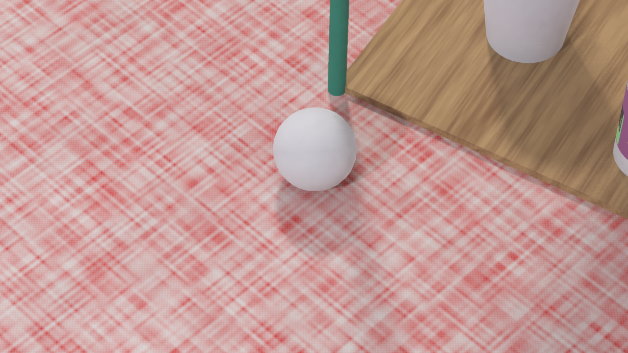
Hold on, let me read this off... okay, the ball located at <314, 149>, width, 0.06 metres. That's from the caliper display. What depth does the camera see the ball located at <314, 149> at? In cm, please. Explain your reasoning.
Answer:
Actual span ≈ 6.0 cm (as stated)
Opposite edges: (273, 149), (356, 149)
Span in pixels = 356 − 273 = 83 px
Focal length ≈ 1900 px
Distance = focal length × actual span / span in pixels = 1900 × 6.0 / 83 = 137.3 cm
